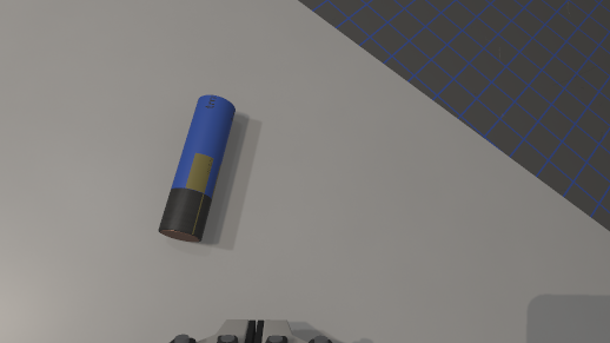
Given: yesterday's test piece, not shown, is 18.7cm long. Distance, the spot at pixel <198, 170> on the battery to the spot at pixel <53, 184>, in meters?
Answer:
approx 0.065 m
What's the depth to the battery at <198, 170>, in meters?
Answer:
Its depth is about 0.175 m.
